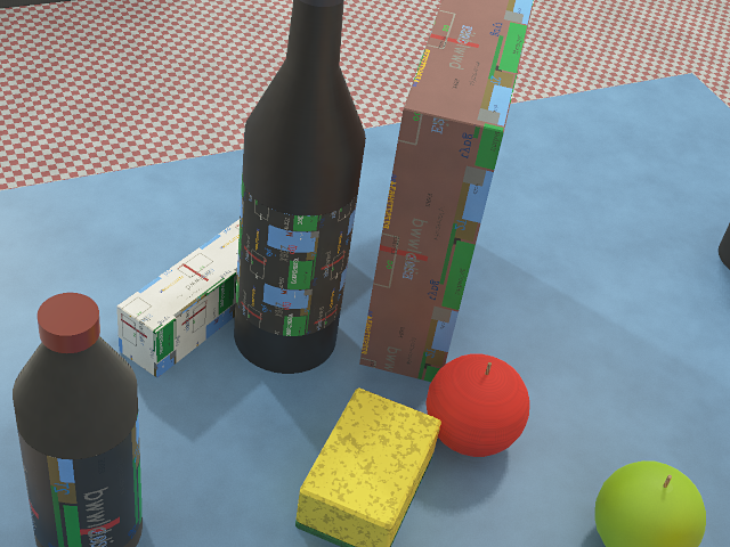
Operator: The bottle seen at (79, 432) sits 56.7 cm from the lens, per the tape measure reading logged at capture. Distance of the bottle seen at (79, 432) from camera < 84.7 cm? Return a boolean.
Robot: True
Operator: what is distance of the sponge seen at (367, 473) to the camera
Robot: 68.5 cm.
